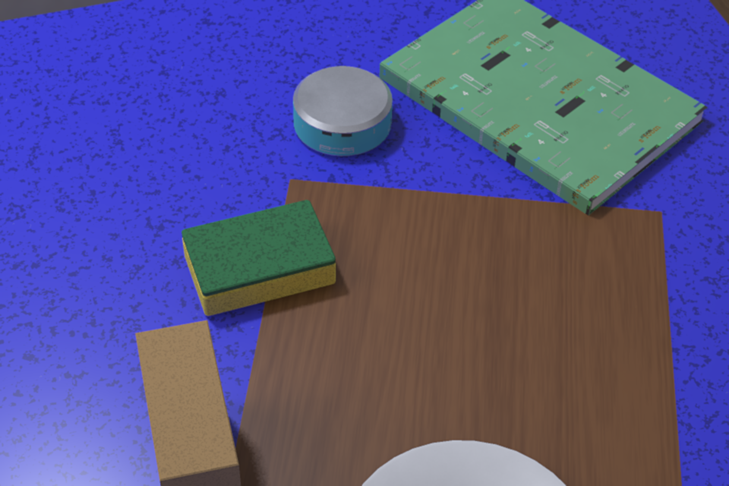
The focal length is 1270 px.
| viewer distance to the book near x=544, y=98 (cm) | 111.5 |
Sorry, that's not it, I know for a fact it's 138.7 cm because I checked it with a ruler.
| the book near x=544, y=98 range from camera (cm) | 138.7 |
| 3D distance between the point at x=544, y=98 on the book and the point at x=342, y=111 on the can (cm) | 22.5 |
